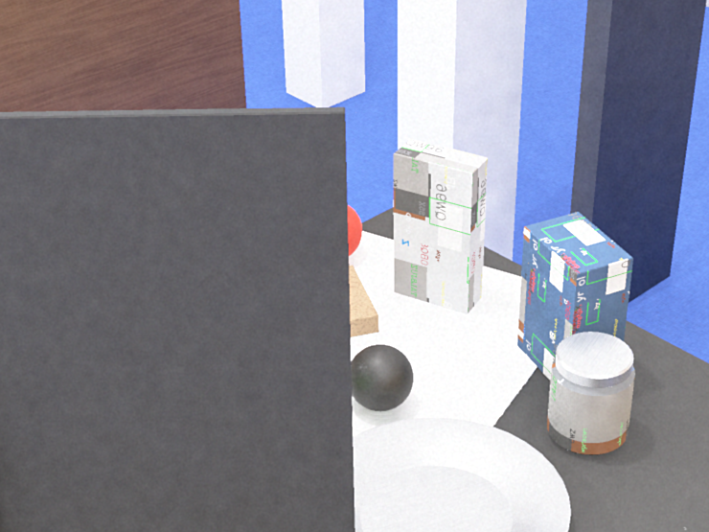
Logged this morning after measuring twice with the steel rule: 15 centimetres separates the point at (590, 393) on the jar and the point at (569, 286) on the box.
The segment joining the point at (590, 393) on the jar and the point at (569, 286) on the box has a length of 15 centimetres.
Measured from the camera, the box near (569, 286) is 176.4 centimetres away.
